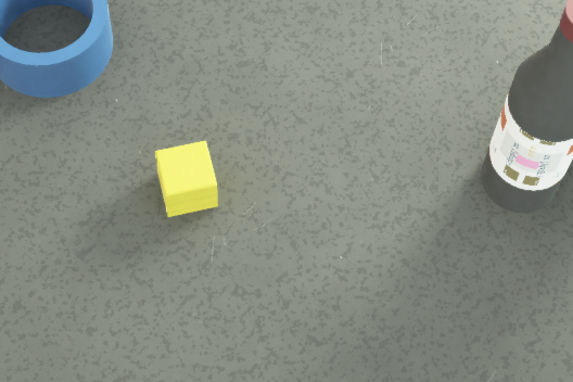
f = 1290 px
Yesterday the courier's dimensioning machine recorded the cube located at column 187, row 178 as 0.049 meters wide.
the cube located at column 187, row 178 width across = 0.049 meters
